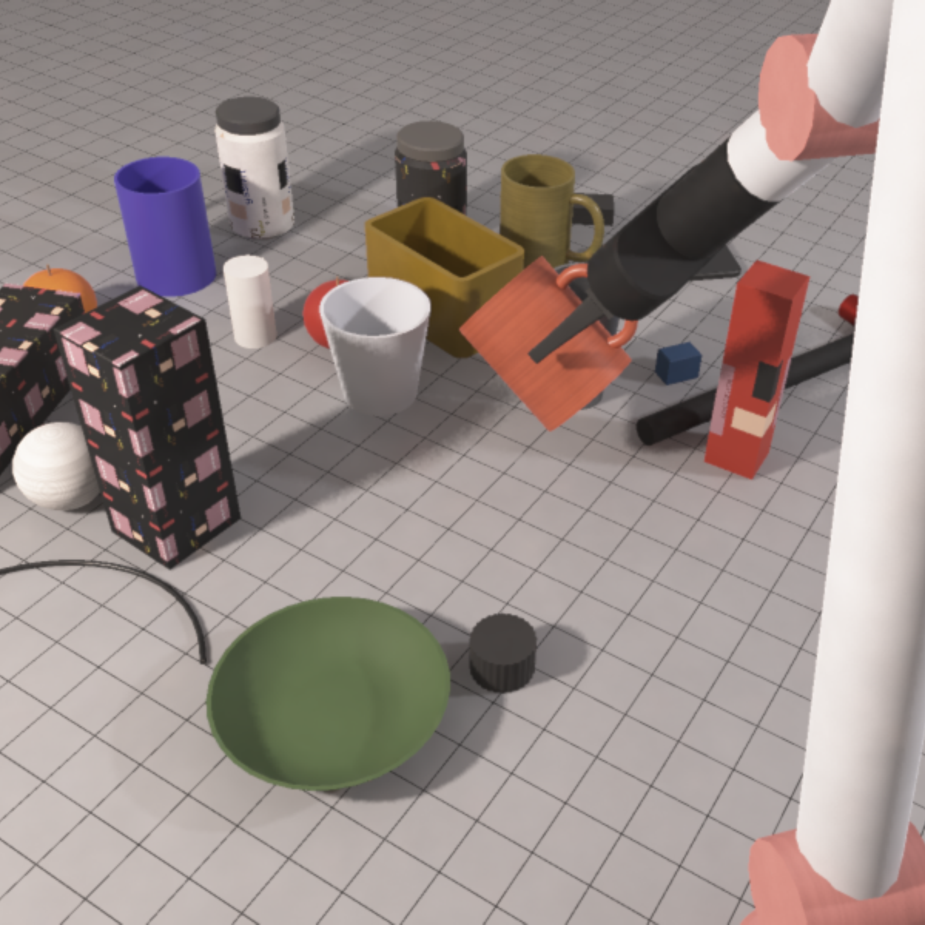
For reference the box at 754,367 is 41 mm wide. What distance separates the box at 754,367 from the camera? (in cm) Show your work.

Real size = 4.1 cm (from the question)
Opposite edges: (722, 362), (785, 377)
Size in pixels = √((785 - 722)² + (377 - 362)²) = 65 px
Focal length ≈ 1130 px
Depth = focal length × real size / size in pixels = 1130 × 4.1 / 65 = 71.3 cm
